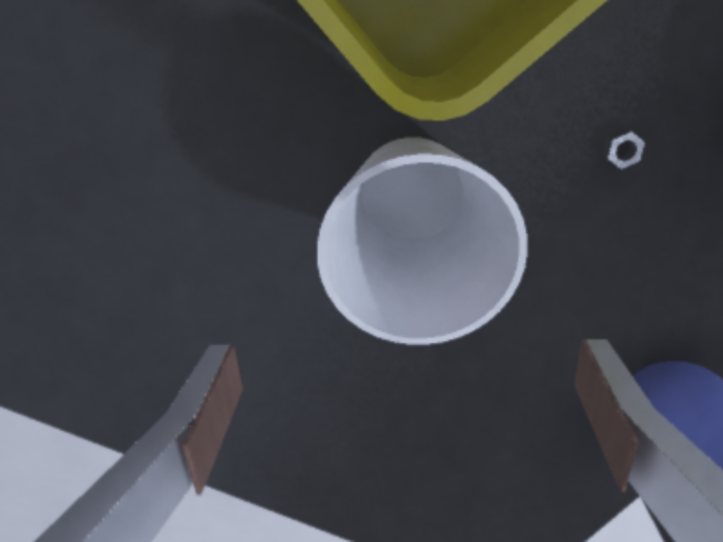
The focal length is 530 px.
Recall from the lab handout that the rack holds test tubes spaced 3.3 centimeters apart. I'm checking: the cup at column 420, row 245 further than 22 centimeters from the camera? Yes
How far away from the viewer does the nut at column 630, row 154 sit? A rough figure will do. Around 26 centimeters
